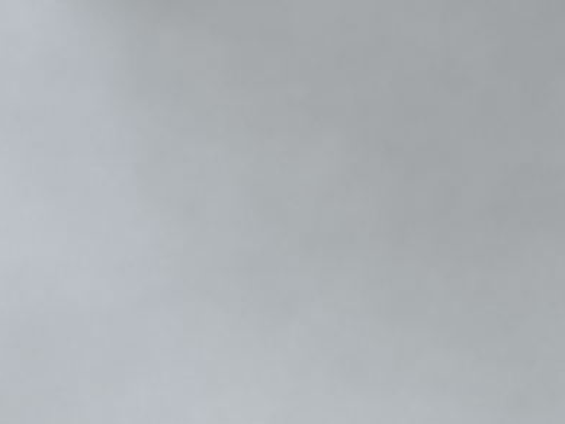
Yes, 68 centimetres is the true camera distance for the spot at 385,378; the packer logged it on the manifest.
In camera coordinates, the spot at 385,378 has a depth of 68 centimetres.
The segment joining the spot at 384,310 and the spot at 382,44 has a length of 8 centimetres.
